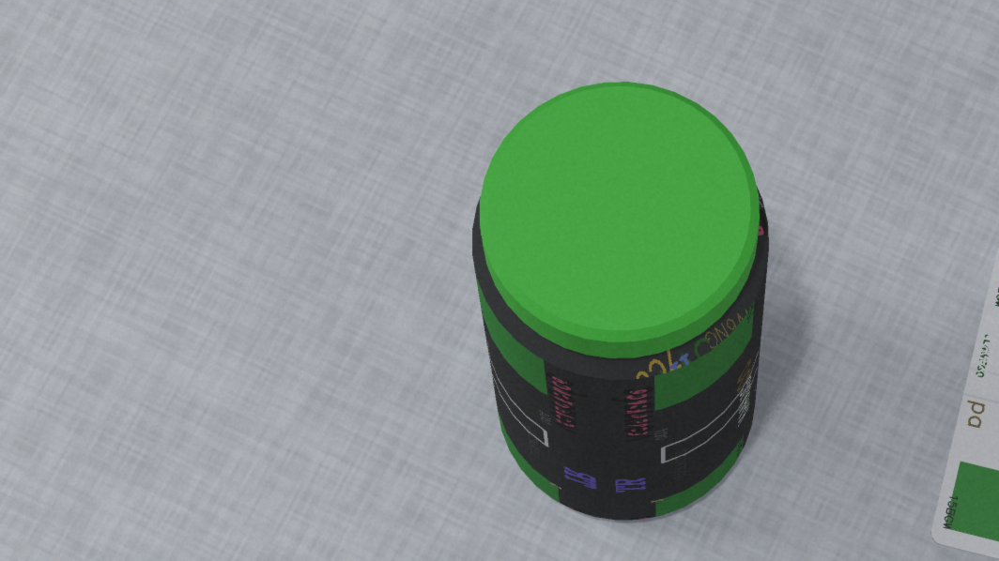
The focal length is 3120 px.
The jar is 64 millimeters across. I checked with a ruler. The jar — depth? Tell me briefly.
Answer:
682 millimeters.
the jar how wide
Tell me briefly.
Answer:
64 millimeters
